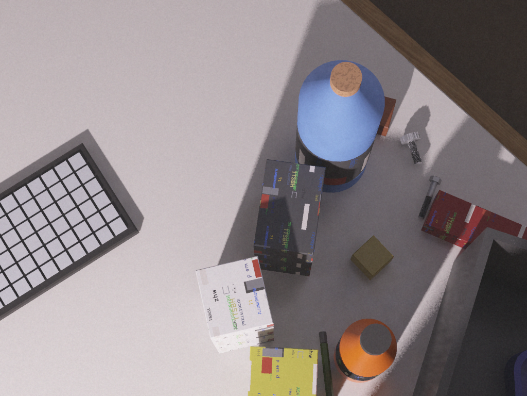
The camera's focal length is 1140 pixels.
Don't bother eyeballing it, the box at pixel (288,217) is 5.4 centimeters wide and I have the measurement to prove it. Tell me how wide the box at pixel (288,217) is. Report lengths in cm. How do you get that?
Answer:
Actual size = 5.4 cm (from the question)
No estimate is needed, so the answer is 5.4 cm.
